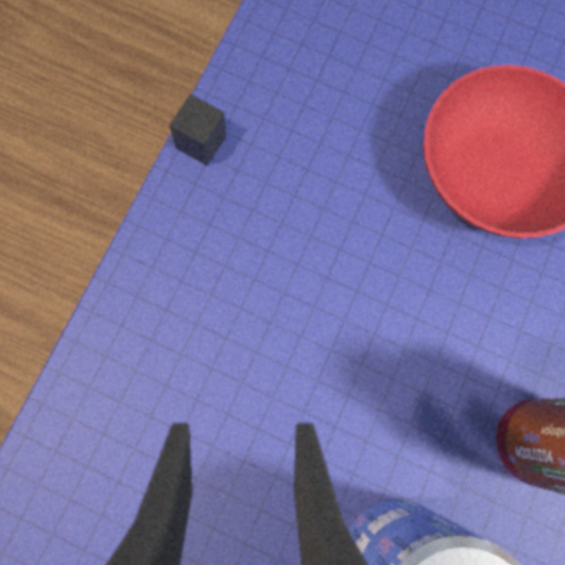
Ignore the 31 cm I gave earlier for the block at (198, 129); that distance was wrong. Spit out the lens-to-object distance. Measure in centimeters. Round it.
36 cm
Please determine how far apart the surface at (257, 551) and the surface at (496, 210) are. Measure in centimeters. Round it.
28 cm
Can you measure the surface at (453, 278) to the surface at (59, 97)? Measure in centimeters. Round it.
96 cm
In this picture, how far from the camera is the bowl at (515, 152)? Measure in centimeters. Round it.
41 cm
